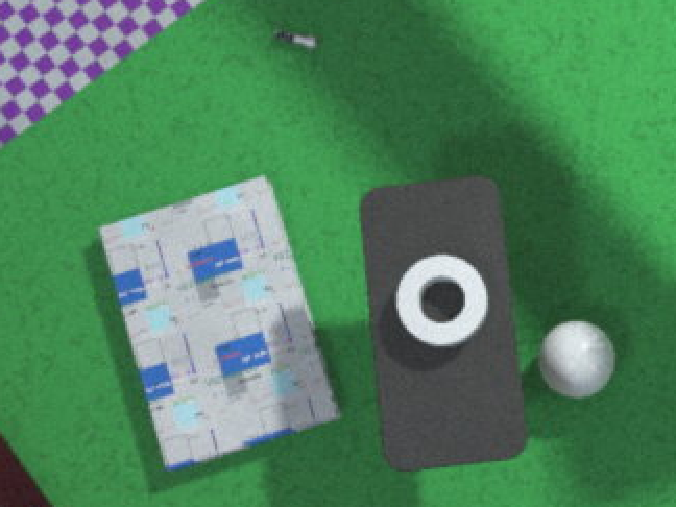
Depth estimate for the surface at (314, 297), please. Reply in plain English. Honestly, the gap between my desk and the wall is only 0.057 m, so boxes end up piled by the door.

The camera is 1.038 m from the surface at (314, 297).

